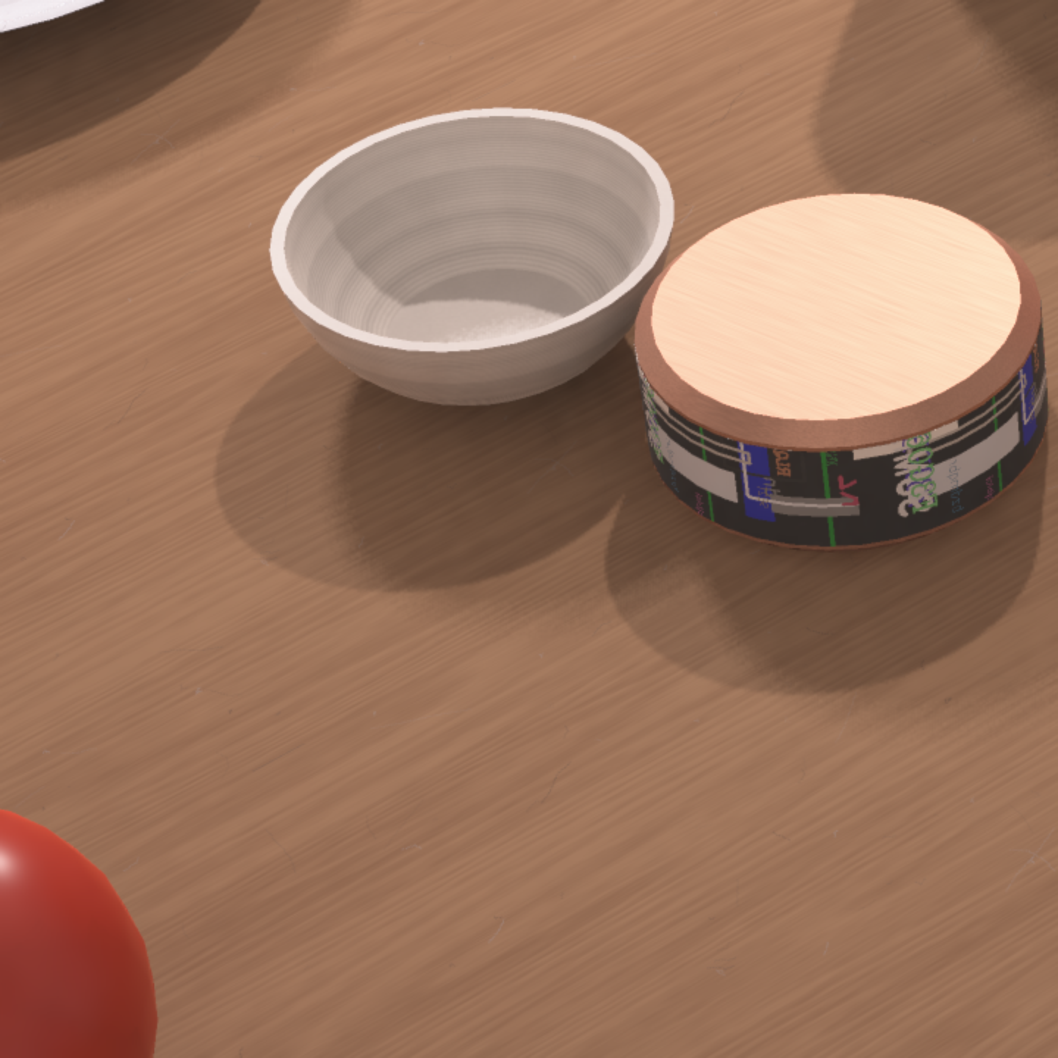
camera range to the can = 1.064 meters
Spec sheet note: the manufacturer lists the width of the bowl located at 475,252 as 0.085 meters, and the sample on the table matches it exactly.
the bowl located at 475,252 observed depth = 1.147 meters
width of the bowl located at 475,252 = 0.085 meters
